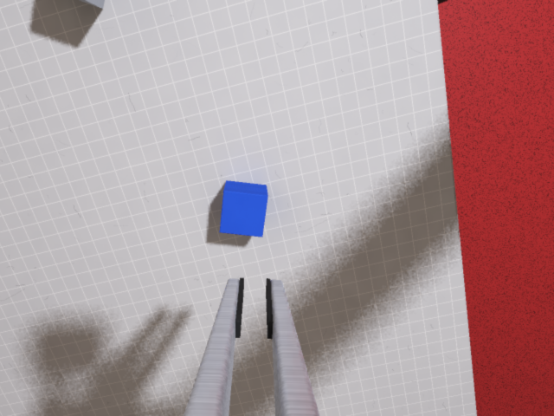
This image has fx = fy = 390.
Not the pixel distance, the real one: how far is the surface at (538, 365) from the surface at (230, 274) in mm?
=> 1346mm.
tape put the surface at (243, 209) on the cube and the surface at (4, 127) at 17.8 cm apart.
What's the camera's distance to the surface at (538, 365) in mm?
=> 1271mm.
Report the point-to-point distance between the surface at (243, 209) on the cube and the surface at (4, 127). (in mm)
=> 178mm.
